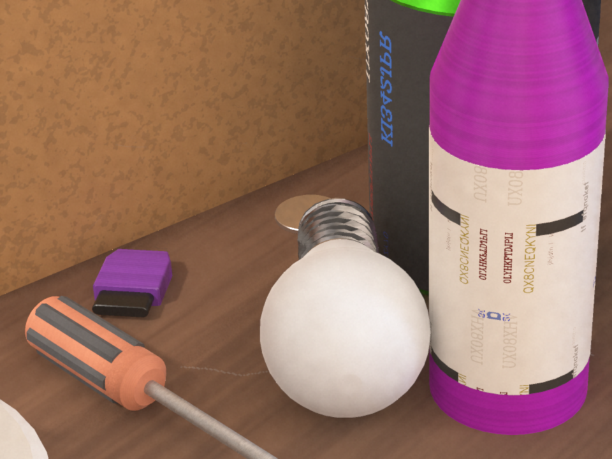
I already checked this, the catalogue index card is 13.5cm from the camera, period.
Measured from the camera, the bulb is 44.3cm away.
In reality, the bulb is 4.8cm wide.
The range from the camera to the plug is 52.5cm.
